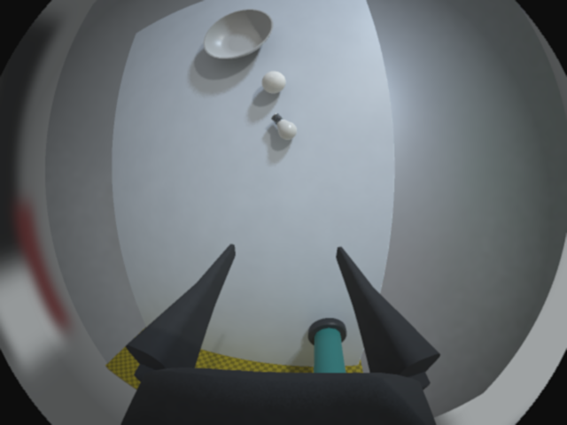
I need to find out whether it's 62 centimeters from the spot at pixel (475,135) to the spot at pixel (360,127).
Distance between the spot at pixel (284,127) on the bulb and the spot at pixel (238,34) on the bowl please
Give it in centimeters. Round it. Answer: 27
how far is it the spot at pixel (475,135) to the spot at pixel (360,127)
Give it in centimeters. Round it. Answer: 136
